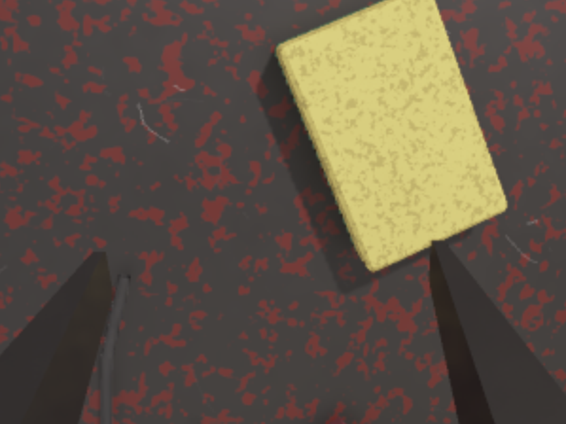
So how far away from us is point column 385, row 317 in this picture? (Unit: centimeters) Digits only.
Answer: 34.4
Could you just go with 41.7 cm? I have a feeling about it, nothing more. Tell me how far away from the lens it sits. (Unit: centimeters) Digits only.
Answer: 34.4
